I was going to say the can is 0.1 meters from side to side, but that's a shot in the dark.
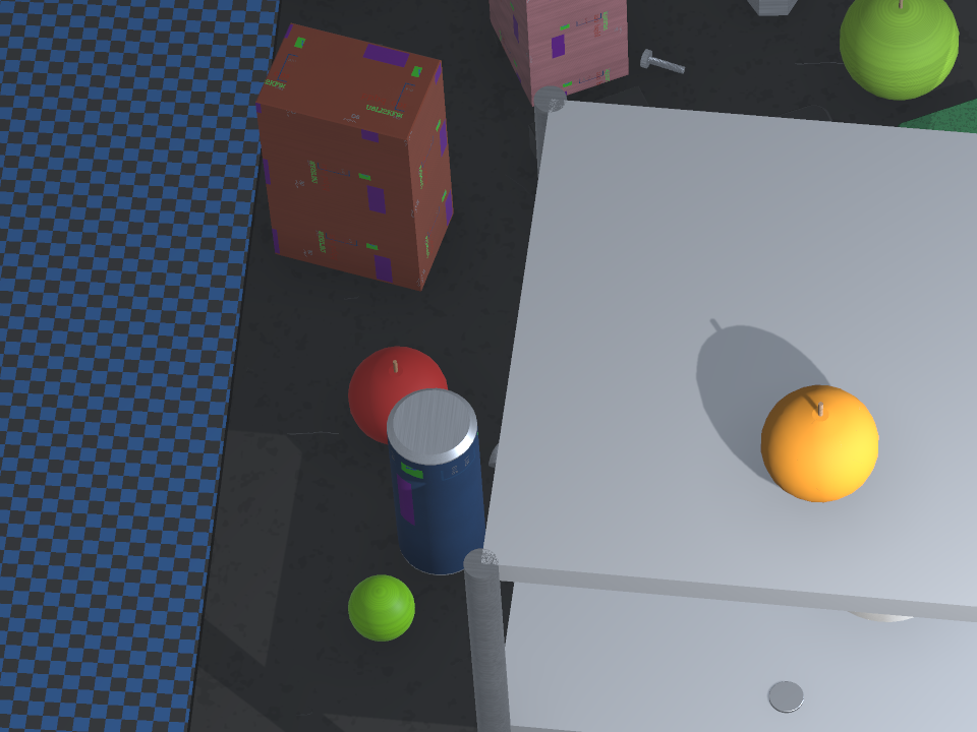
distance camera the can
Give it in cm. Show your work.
Actual size ~ 5.1 cm
Edges: (393, 485), (480, 478)
Size in the image = sqrt((480 - 393)**2 + (485 - 478)**2) = 87 px
Focal length ~ 5170 px
Depth = focal length * actual size / size in the image = 5170 * 5.1 / 87 = 303.1 cm
